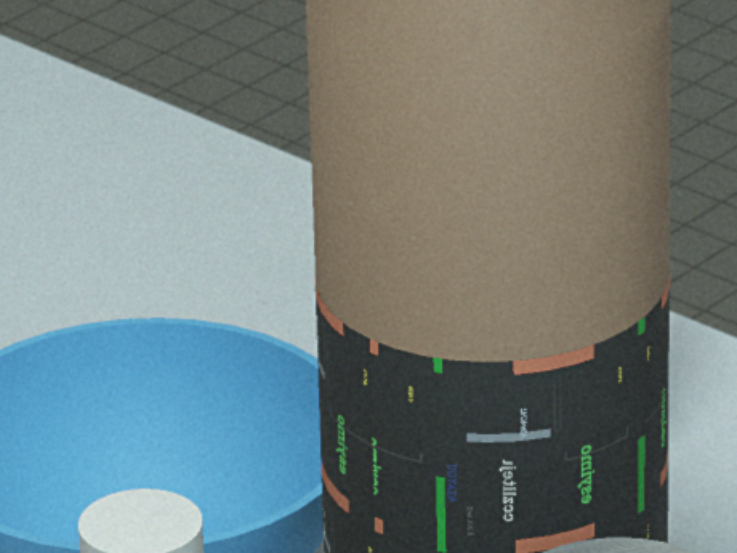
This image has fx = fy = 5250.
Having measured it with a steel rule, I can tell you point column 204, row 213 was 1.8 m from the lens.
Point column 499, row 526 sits 1.4 m from the camera.
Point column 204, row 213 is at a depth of 1.8 m.
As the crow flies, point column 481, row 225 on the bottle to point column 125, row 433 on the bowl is 0.3 m.
